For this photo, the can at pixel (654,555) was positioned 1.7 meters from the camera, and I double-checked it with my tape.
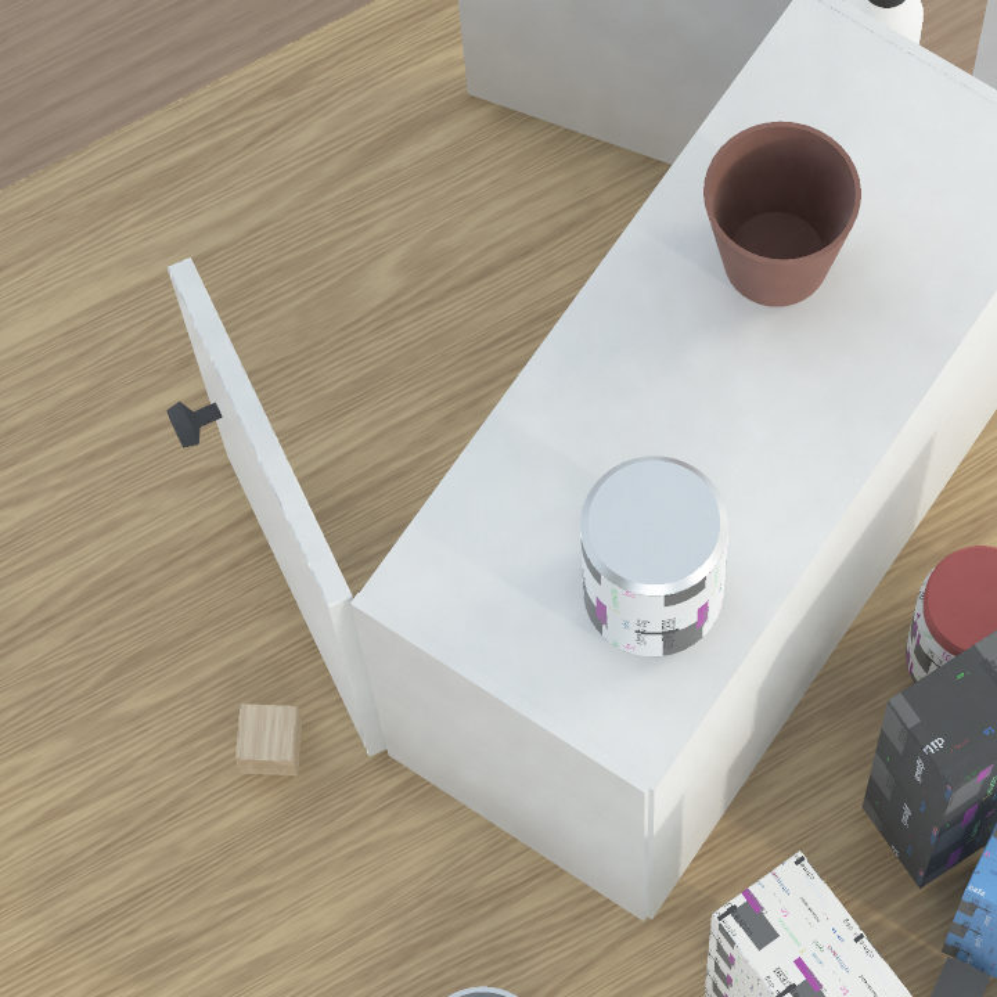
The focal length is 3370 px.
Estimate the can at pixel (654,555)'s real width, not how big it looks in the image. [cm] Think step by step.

Depth = 170.0 cm, as given
Endpoints: (582, 555), (726, 555)
Size in pixels = 726 - 582 = 144 px
Physical size = depth · size in pixels / focal length = 170.0 · 144 / 3370 = 7.3 cm
